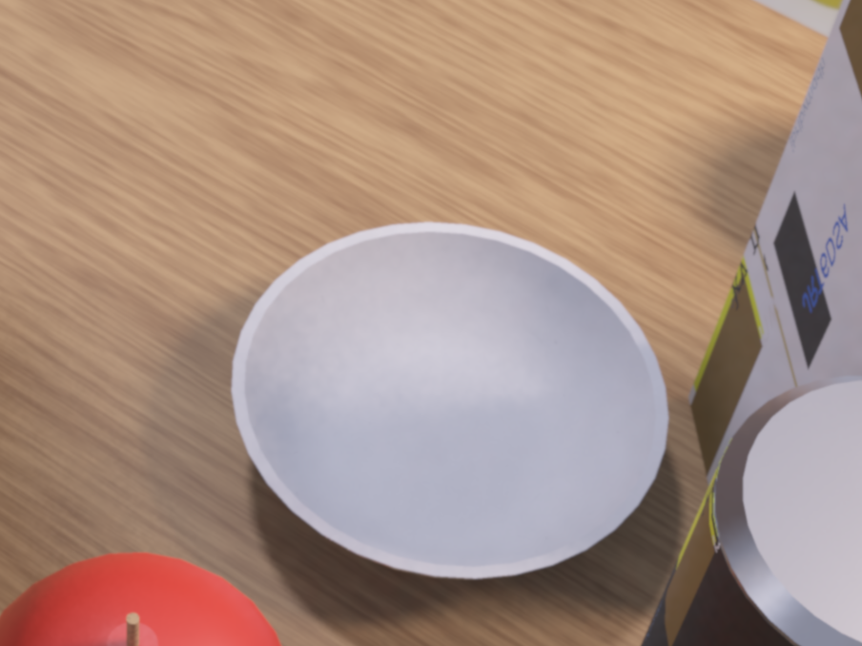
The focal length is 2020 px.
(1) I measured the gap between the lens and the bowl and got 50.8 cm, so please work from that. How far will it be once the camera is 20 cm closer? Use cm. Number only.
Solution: 30.8
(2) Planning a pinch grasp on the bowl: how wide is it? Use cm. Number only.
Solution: 10.5
